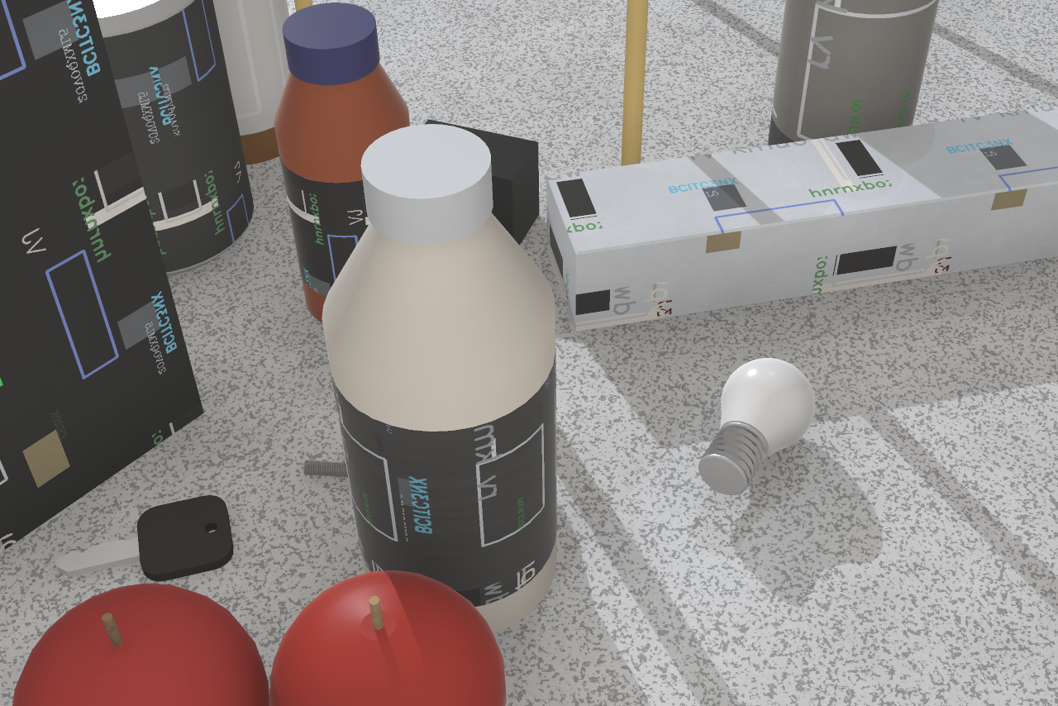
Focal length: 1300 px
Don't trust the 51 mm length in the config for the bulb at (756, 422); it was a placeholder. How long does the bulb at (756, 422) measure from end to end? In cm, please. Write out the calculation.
Distance ≈ 41.1 cm
Opposite edges: (699, 472), (800, 371)
Size in the image = √((800 - 699)² + (472 - 371)²) = 143 px
True size = distance × size in the image / focal length = 41.1 × 143 / 1300 = 4.5 cm
